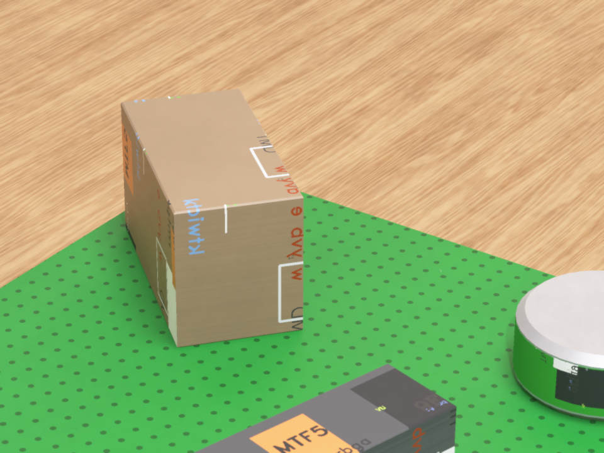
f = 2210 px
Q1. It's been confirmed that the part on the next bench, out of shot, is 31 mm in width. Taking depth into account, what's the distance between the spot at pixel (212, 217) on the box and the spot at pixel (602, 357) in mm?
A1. Approximately 192 mm.

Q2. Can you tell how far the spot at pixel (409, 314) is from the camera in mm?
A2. Approximately 1091 mm.

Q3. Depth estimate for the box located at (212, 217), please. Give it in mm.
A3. Approximately 1033 mm.

